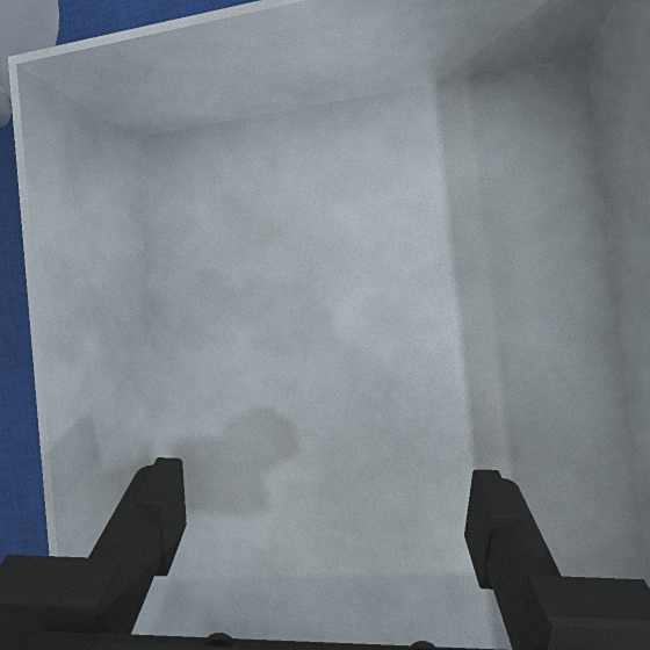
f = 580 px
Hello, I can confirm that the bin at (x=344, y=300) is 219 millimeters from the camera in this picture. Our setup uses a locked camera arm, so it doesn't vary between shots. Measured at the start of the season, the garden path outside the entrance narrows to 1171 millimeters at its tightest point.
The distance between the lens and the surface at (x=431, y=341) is 212 millimeters.
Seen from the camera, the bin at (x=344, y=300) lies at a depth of 219 millimeters.
